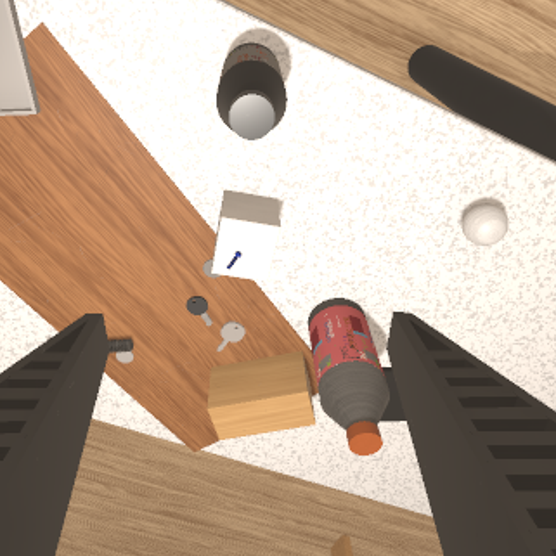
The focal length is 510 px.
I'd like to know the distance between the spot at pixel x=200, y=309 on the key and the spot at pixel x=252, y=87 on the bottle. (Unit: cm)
around 30 centimeters
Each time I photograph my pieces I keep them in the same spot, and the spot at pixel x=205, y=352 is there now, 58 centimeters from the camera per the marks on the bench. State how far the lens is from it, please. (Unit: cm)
58 centimeters
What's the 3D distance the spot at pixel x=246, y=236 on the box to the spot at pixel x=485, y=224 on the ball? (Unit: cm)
around 21 centimeters
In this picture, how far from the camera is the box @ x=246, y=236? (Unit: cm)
around 44 centimeters
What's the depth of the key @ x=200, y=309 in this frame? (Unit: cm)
around 54 centimeters
